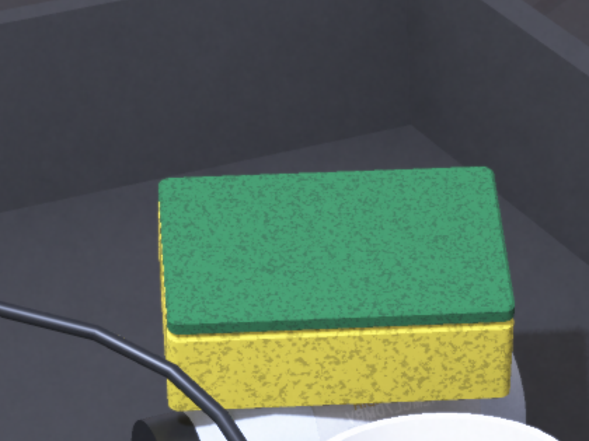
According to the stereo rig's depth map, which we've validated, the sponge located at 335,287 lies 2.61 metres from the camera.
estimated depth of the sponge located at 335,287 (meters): 2.61
